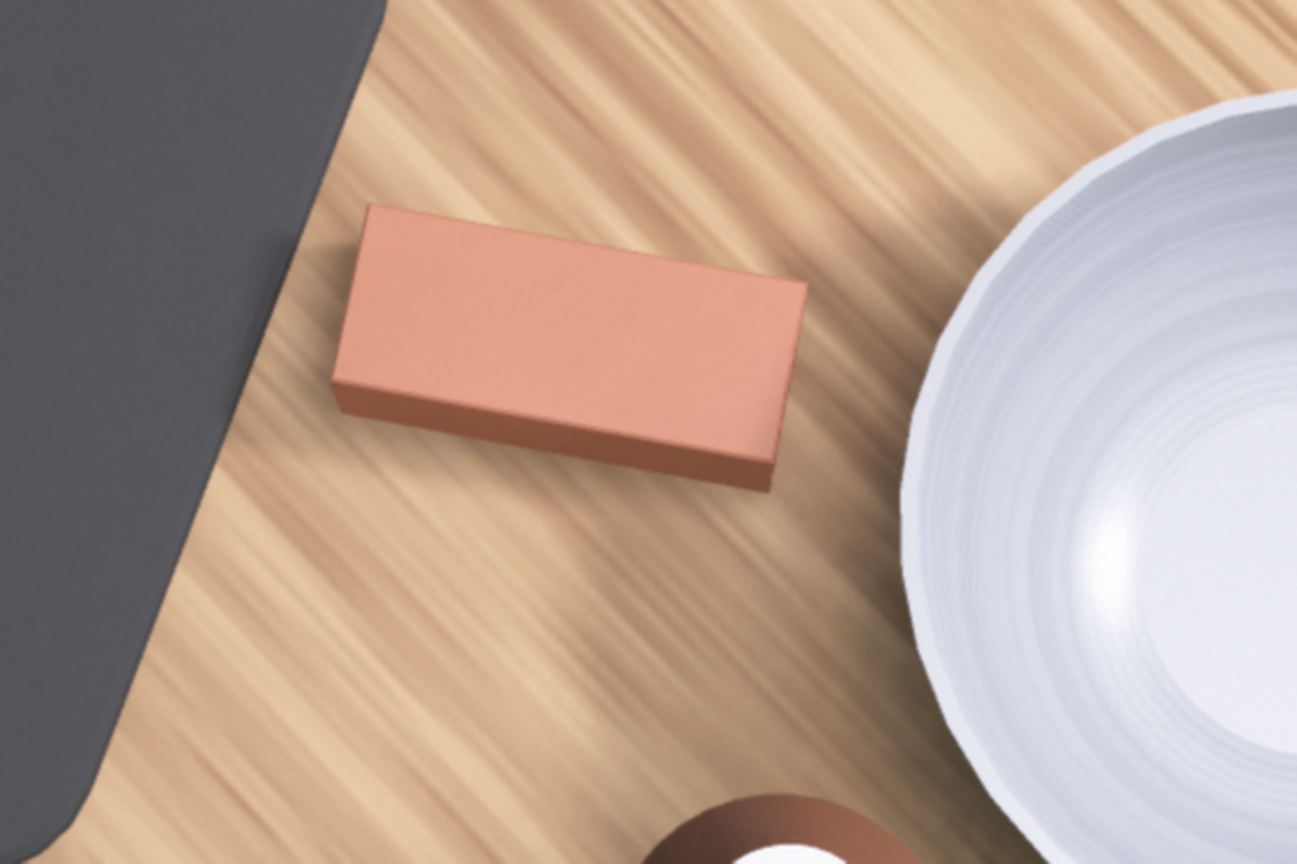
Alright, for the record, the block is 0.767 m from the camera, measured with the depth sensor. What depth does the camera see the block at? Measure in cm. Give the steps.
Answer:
Depth = 76.7 cm (given)
So the depth is 76.7 cm.
